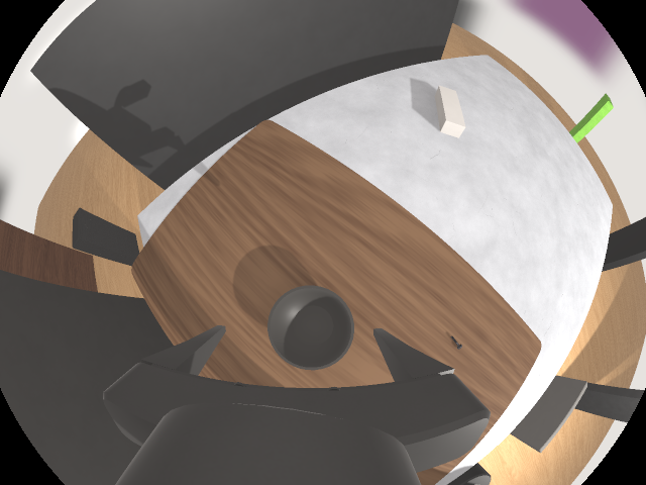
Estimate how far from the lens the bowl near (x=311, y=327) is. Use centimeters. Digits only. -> 24.4
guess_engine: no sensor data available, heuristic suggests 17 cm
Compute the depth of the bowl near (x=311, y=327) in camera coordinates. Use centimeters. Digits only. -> 24.4
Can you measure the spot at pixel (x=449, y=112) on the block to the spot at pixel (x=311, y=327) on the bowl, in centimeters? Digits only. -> 40.3
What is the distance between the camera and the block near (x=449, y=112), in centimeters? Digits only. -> 29.2
